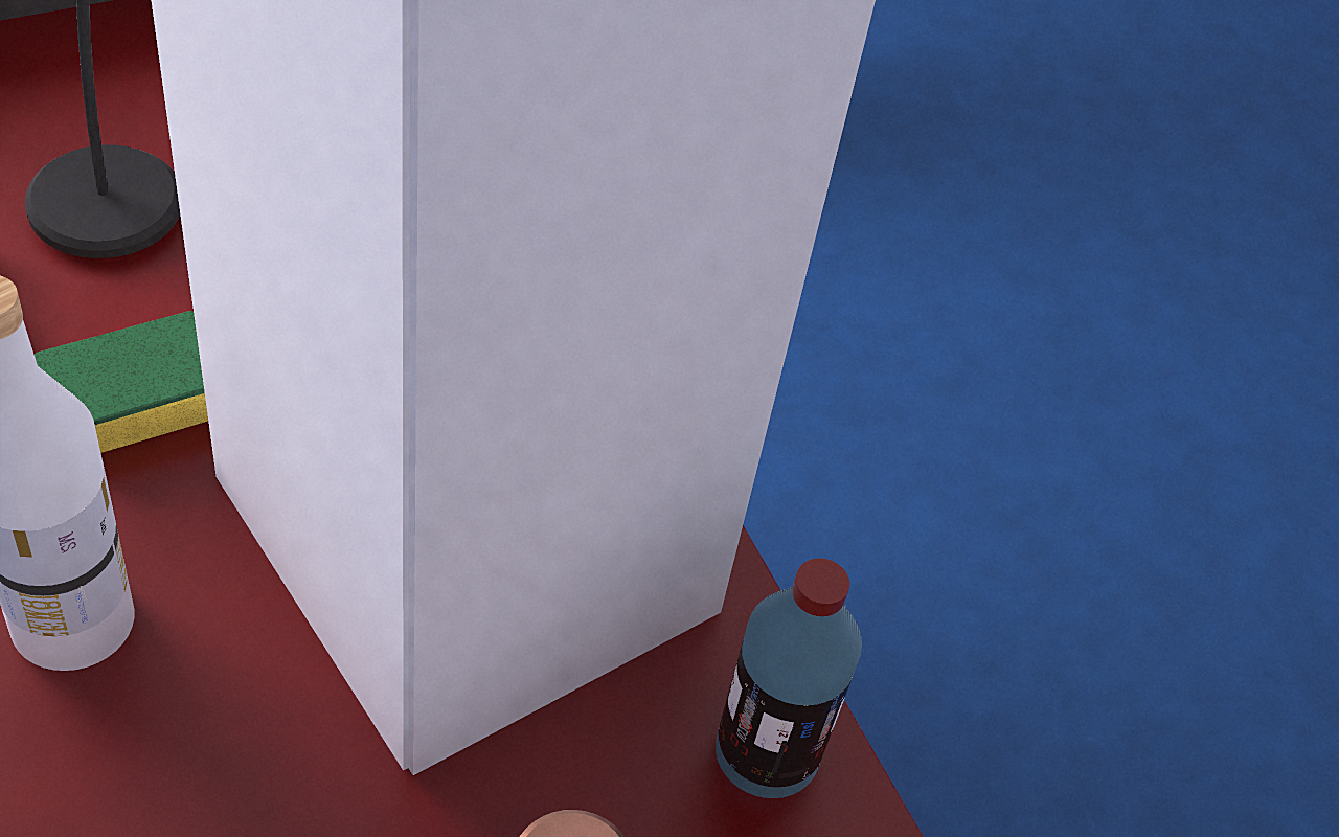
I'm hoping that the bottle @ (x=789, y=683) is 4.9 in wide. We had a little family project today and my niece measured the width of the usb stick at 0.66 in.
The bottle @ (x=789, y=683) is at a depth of 39.4 in.
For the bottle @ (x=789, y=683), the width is 2.5 in.
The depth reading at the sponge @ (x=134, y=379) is 47.5 in.
